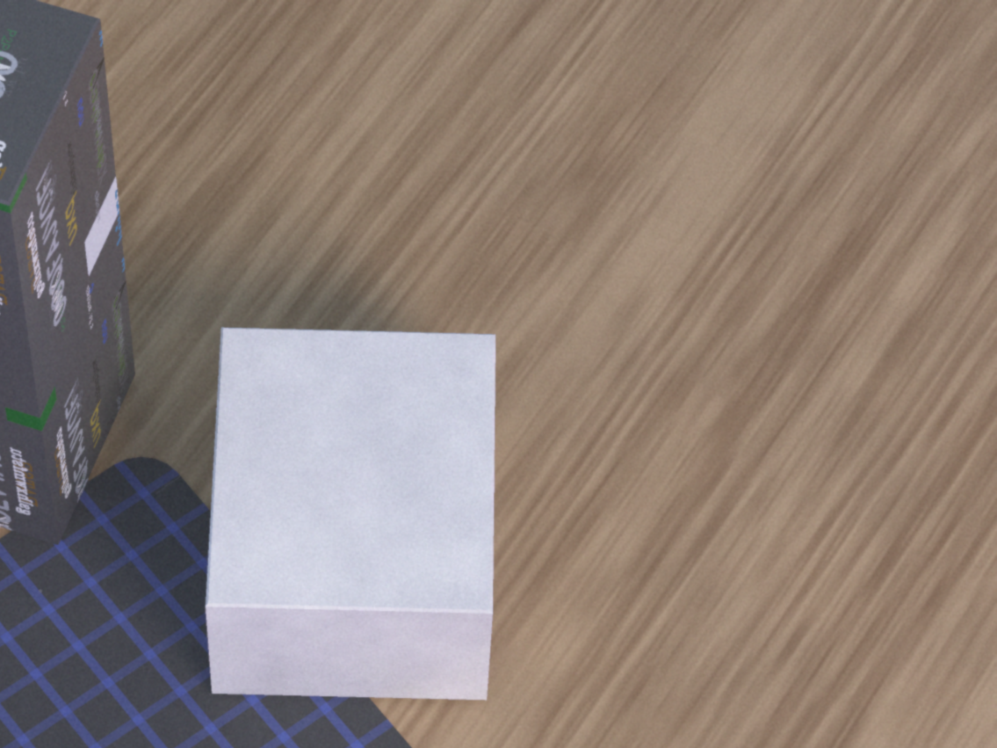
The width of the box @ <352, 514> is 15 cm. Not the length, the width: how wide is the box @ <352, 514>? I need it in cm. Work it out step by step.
Physical size = 15.0 cm (given)
No estimate is needed, so the answer is 15.0 cm.
